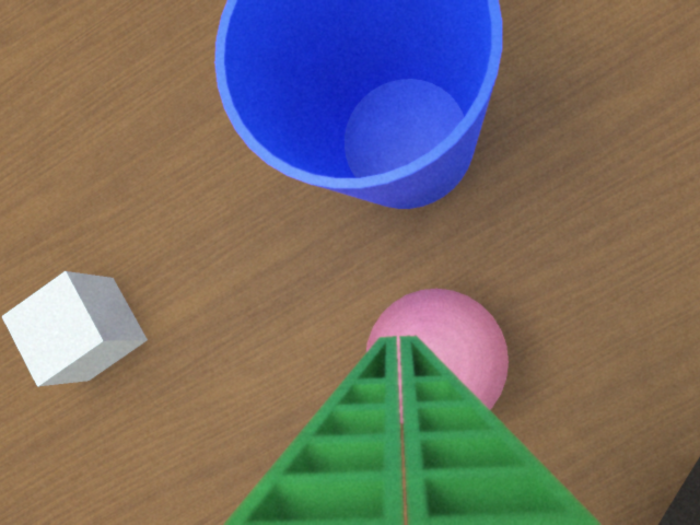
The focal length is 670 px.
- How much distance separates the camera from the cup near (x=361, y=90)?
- ~30.5 cm
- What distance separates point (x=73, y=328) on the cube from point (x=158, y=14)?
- ~16.3 cm
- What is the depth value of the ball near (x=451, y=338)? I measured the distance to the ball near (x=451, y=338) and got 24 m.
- I think there's been a mix-up: it looks like 24.1 cm, not 24 m.
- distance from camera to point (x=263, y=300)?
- ~31.7 cm
